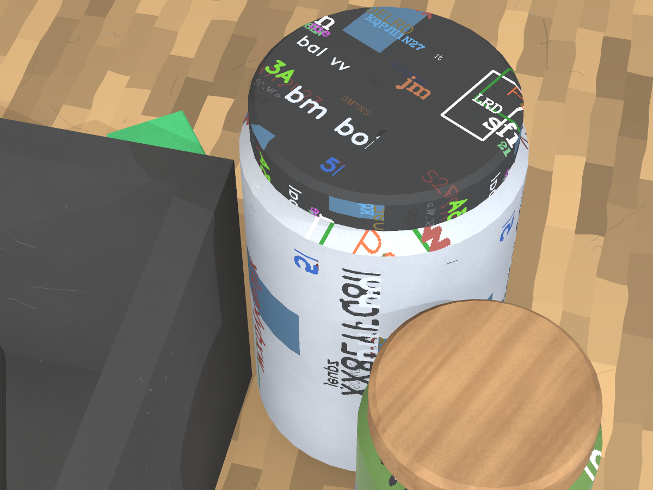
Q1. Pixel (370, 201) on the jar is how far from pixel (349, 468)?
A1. 14 cm

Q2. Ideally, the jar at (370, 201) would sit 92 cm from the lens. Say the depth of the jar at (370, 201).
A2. 36 cm

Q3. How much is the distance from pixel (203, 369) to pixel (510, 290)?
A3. 16 cm

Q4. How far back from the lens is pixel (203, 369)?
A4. 42 cm

